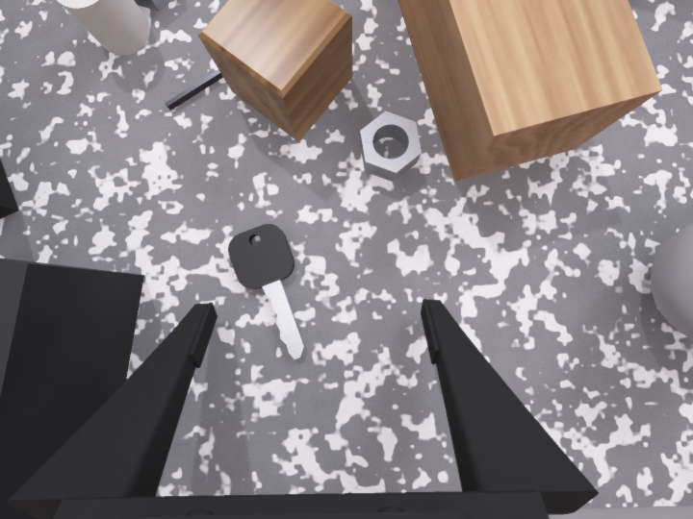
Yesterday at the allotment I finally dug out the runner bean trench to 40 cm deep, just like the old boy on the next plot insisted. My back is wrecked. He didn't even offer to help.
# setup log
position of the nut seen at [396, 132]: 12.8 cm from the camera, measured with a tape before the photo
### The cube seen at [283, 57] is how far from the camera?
10.3 cm from the camera.

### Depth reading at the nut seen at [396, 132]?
The depth is 12.8 cm.

